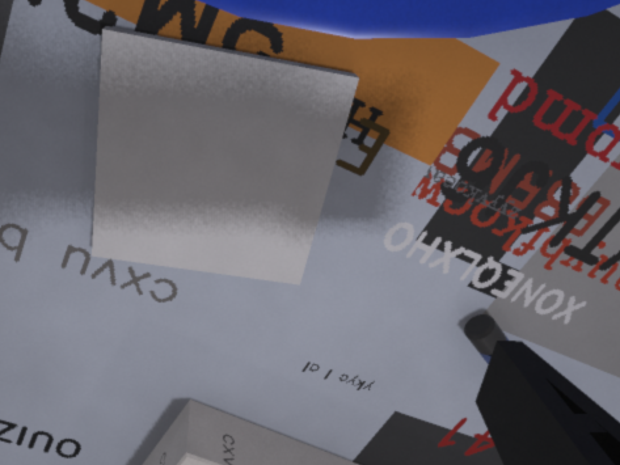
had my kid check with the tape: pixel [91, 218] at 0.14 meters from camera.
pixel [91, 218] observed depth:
0.14 meters.
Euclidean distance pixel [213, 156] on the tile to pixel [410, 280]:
0.07 meters.
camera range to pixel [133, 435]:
0.18 meters.
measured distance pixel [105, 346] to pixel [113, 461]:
0.06 meters.
